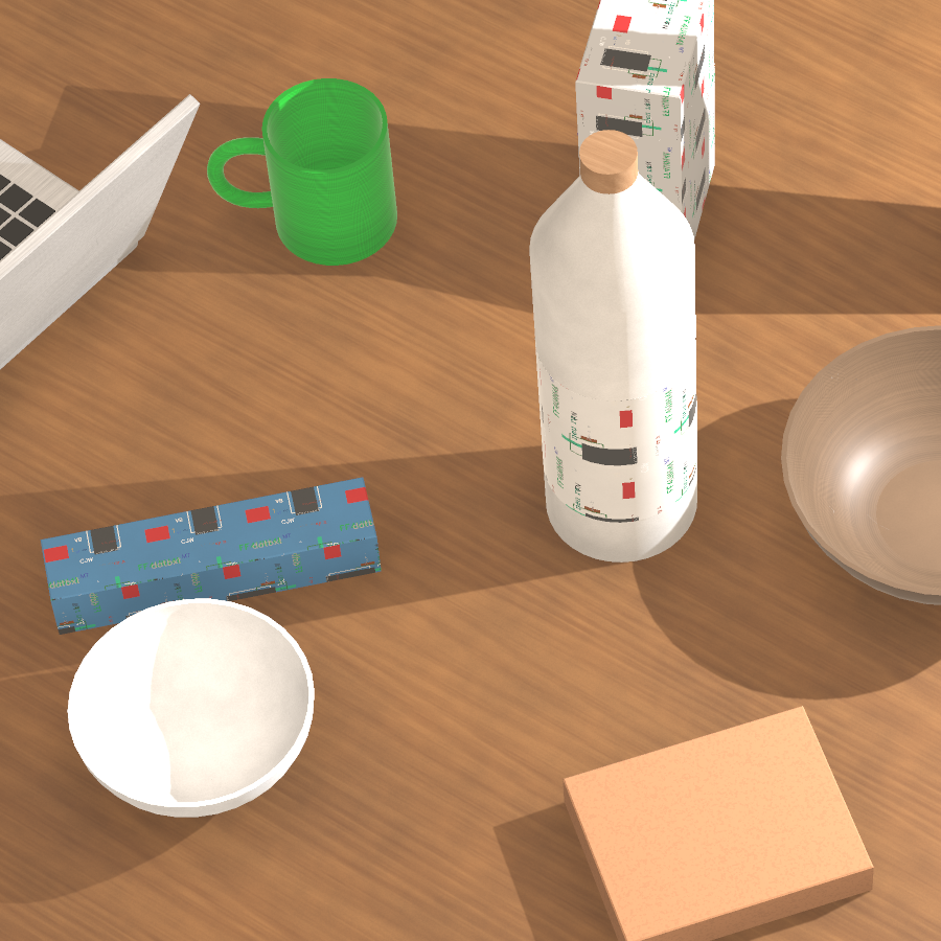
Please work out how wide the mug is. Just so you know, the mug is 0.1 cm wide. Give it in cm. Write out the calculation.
0.1 cm can't be right, so I'll go by the picture.
Depth: about 235.7 cm
Opposite edges: (266, 109), (382, 246)
Apparent size = sqrt((382 - 266)^2 + (246 - 109)^2) = 180 px
Focal length: about 3920 px
Actual size = depth * apparent size / focal length = 235.7 * 180 / 3920 = 10.8 cm
